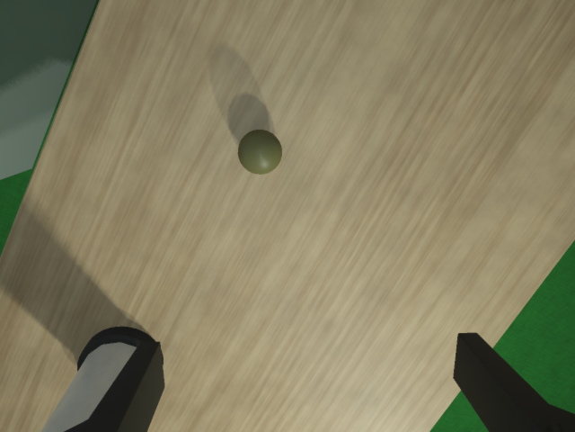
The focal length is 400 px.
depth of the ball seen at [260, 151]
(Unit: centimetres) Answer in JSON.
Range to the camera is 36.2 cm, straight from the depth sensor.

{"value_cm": 36.2}

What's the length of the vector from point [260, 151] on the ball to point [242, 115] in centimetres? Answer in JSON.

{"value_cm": 5.4}

